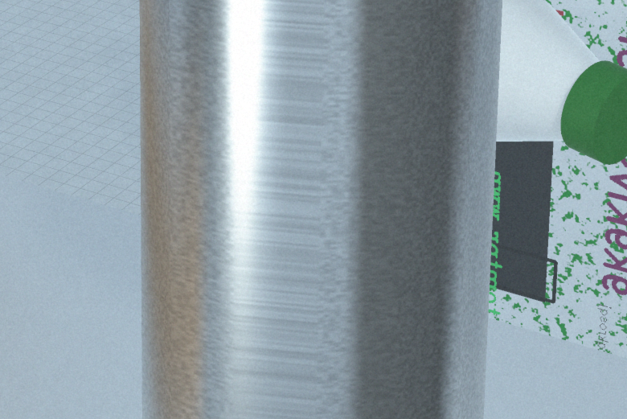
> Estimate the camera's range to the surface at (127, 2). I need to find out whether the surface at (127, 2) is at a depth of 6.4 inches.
137 inches.
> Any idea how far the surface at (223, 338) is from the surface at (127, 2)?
124.6 inches.
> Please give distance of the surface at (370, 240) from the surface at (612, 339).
70.3 inches.
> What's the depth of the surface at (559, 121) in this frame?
26.9 inches.
